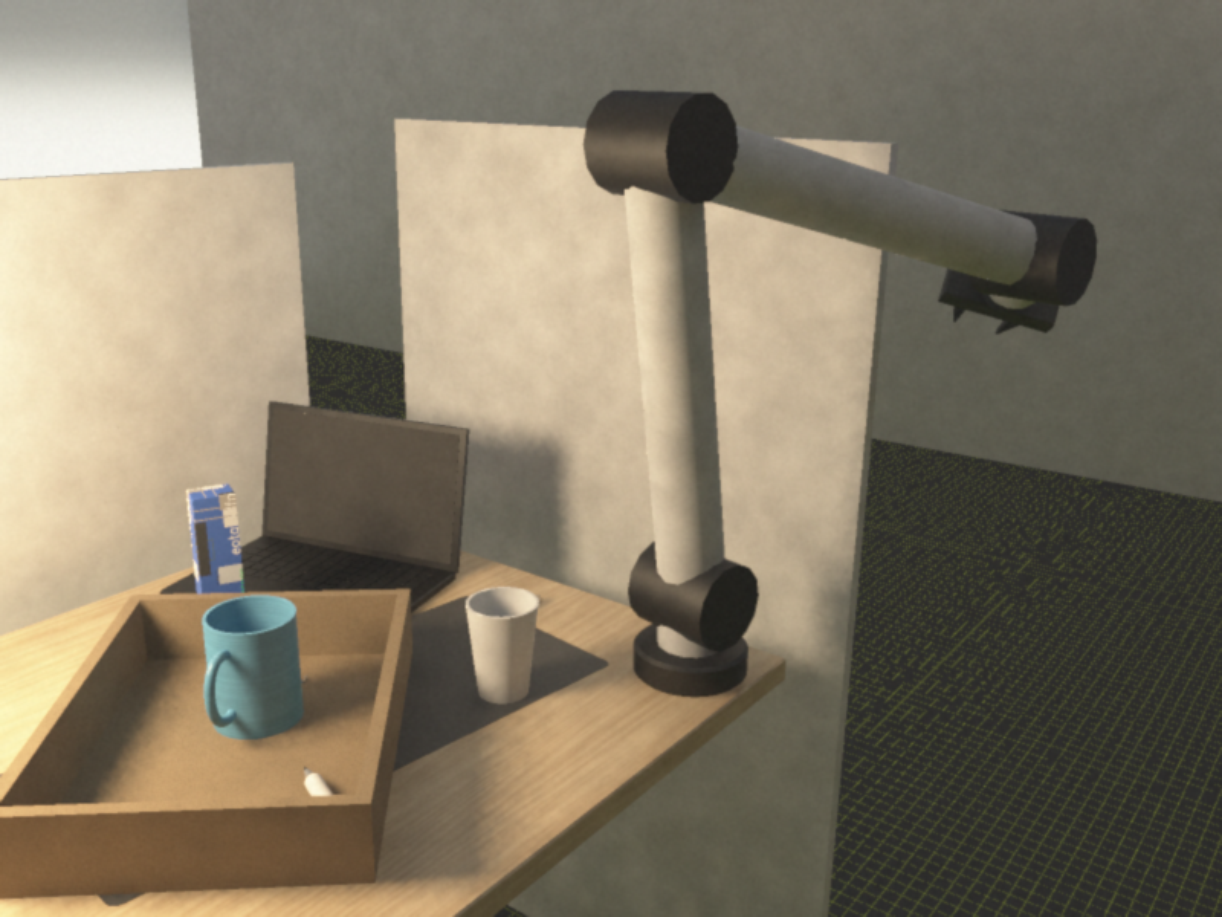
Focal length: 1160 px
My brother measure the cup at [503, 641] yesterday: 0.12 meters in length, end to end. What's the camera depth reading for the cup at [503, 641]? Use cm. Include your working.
True span ~ 12.0 cm (your figure)
Endpoints: (502, 587), (502, 702)
Apparent span = 702 - 587 = 115 px
Depth = focal length * true span / apparent span = 1160 * 12.0 / 115 = 121.0 cm
